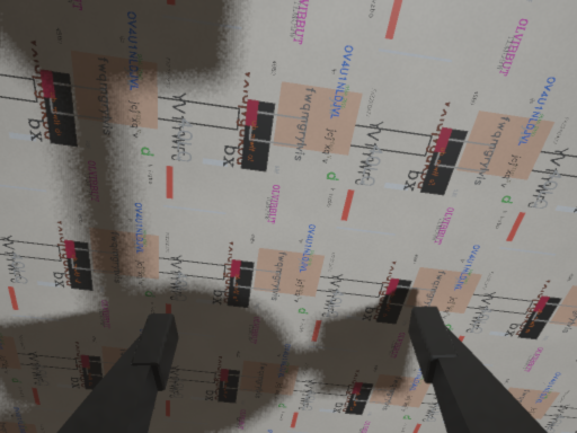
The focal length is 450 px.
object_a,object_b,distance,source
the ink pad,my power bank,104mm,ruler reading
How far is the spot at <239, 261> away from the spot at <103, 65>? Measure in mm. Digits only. 68
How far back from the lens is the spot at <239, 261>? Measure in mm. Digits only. 143
